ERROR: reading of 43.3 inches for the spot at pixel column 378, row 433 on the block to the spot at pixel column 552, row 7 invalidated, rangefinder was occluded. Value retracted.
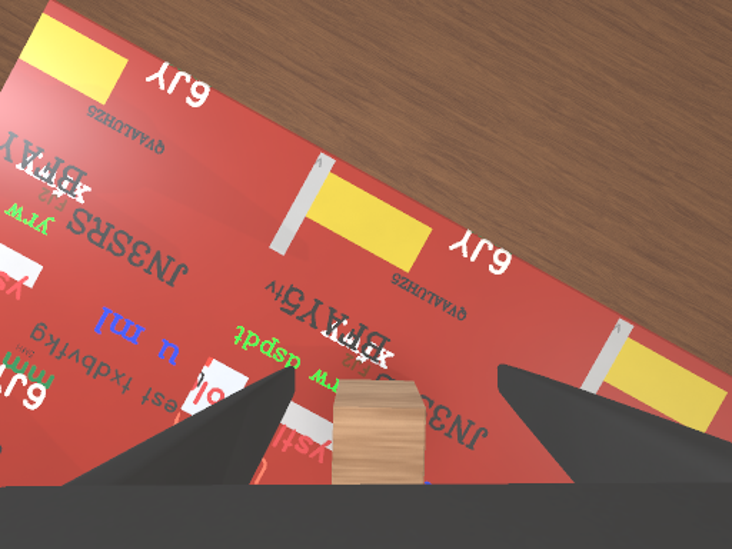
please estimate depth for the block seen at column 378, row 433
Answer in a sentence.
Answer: I'd estimate 8.7 inches.
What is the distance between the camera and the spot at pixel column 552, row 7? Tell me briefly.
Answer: 43.8 inches.
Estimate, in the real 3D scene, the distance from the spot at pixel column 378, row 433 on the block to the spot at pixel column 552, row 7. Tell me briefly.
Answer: 54.8 inches
